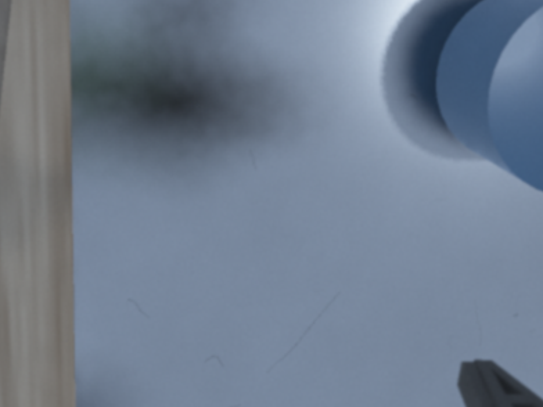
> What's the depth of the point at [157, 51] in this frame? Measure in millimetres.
217mm
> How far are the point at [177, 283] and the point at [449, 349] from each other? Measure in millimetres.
108mm
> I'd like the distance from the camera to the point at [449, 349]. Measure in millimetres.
263mm
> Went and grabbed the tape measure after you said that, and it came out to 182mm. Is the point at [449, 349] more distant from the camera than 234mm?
nope
